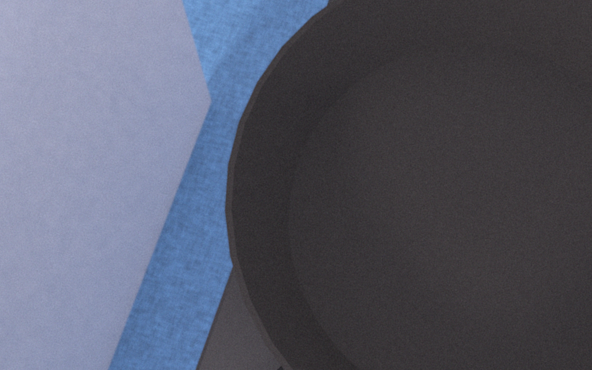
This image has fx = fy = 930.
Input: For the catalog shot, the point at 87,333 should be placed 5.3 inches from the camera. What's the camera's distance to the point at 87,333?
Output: The camera is 41.7 inches from the point at 87,333.
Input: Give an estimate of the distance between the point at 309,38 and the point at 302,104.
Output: Just about 1.3 inches.
